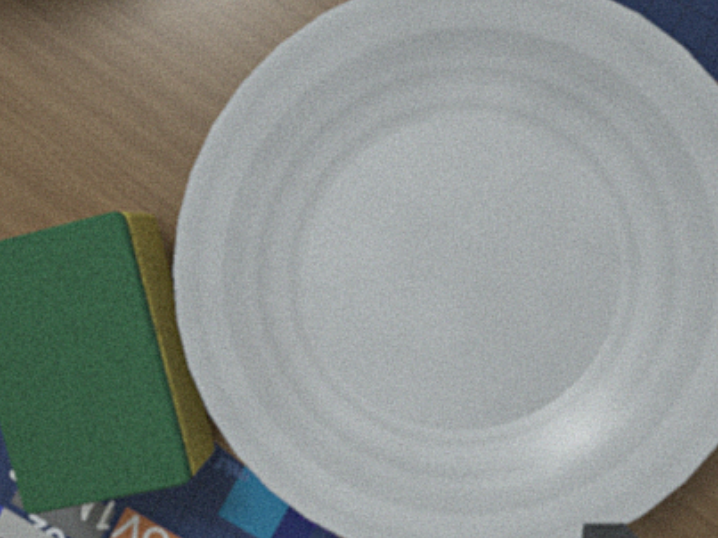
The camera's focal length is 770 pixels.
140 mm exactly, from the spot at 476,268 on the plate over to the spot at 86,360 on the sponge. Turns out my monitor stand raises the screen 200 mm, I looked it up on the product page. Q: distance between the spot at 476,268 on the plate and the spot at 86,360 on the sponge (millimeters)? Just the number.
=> 140
